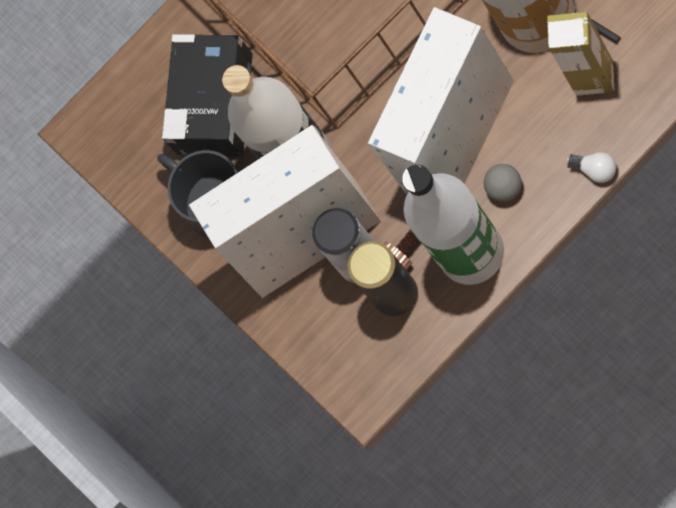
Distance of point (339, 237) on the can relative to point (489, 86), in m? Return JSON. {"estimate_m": 0.25}
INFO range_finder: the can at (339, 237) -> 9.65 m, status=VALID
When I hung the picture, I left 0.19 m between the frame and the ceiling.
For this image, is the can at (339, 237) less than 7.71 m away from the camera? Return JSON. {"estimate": false}
